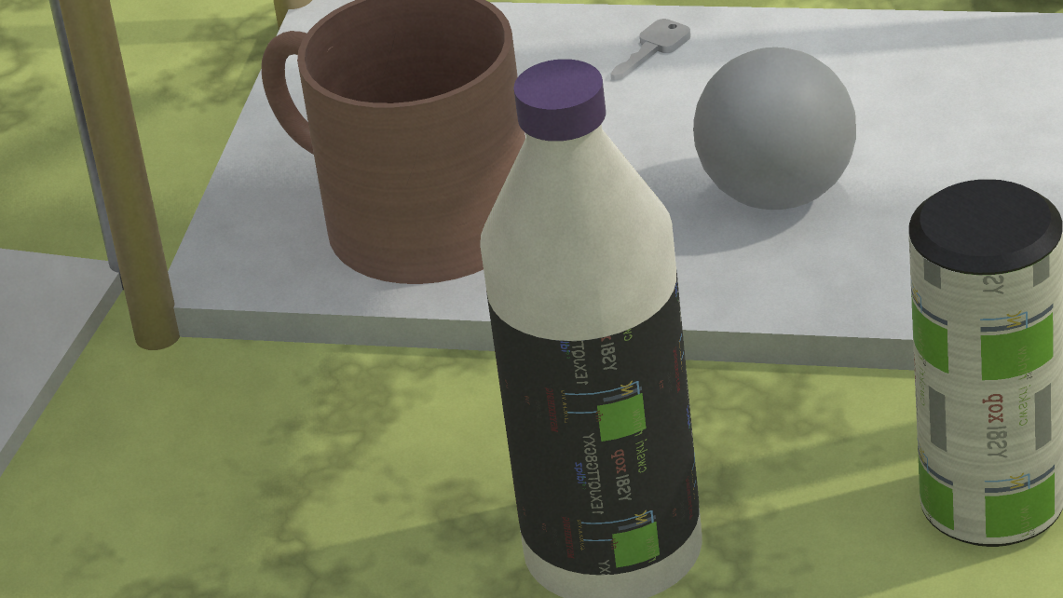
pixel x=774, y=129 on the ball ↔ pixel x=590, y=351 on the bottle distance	216 mm
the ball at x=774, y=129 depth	1304 mm
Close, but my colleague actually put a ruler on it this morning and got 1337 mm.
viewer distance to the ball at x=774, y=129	1337 mm
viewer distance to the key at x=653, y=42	1489 mm
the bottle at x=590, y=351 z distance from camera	1150 mm
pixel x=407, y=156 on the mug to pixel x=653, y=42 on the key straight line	201 mm
